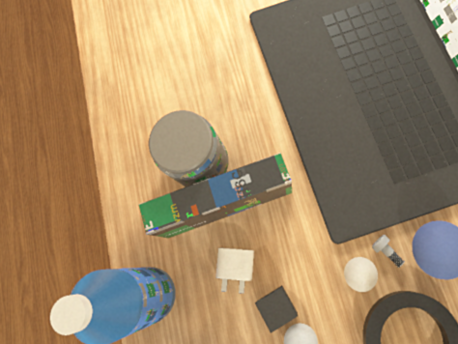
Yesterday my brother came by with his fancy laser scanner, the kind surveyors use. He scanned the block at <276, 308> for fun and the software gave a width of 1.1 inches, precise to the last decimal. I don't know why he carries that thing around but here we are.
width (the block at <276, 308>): 1.1 inches
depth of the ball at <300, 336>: 14.4 inches
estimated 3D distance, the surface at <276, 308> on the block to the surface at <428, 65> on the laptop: 11 inches
